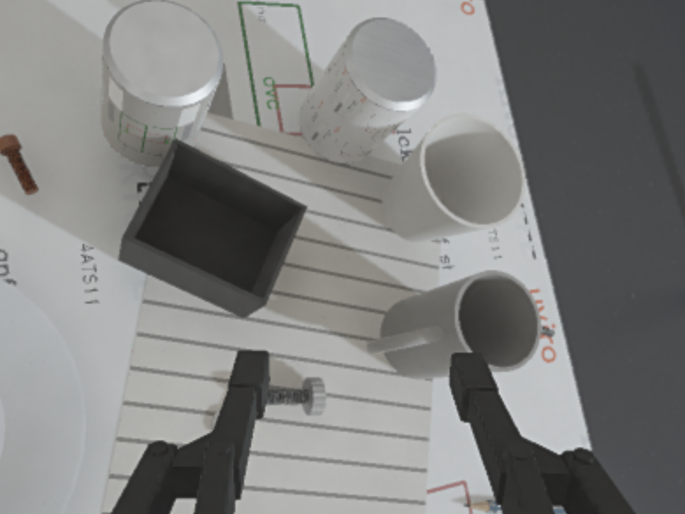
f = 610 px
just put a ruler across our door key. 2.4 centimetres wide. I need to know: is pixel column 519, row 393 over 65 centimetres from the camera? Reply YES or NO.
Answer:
NO
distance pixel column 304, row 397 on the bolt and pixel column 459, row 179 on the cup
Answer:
23 centimetres
